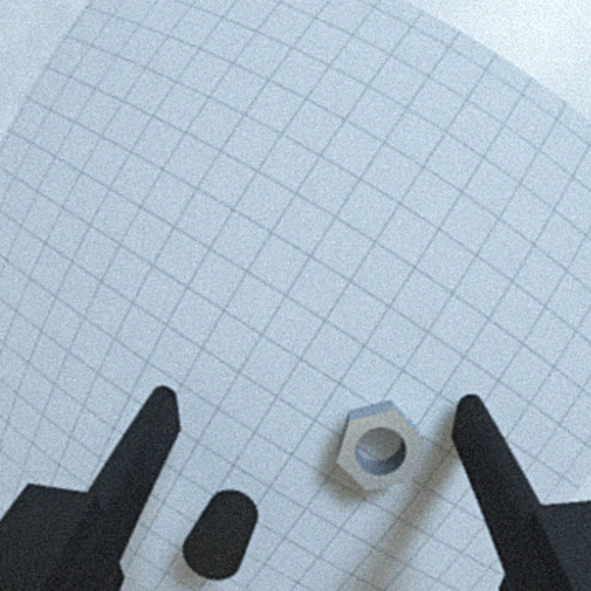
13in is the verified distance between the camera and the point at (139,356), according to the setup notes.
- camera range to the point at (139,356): 13in
